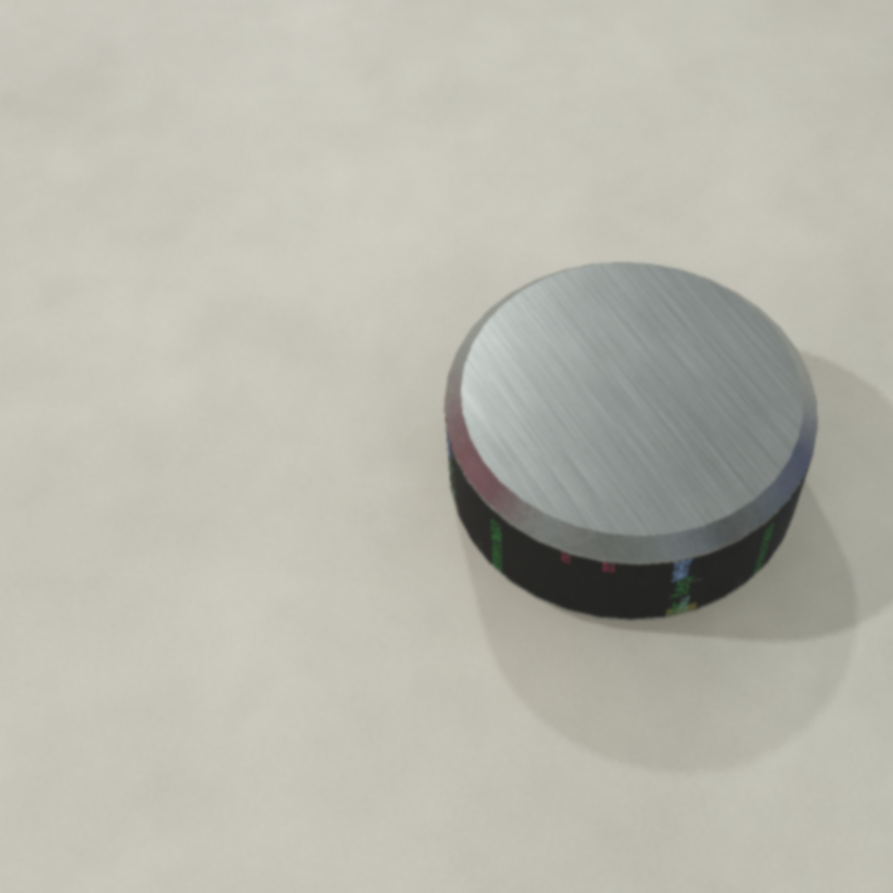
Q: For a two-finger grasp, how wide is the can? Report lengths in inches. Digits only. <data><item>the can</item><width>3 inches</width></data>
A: 3
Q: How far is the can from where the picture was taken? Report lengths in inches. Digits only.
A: 10.7
